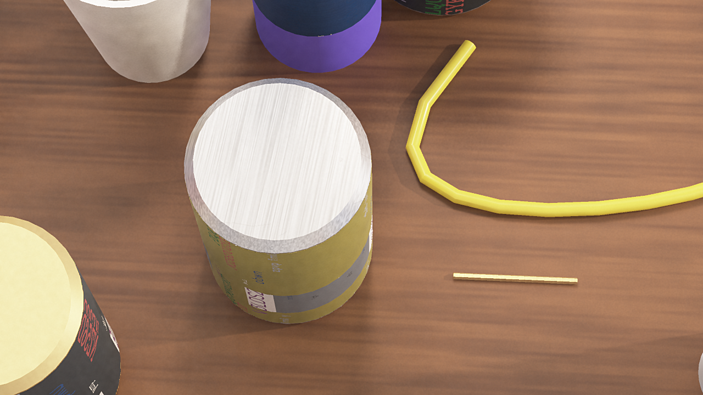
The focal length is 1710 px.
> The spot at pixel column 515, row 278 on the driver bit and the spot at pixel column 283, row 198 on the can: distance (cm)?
14.6
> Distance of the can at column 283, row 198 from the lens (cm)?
66.5
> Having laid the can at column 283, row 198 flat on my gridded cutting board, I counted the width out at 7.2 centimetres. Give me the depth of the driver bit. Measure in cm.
76.7
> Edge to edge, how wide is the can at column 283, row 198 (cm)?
7.2
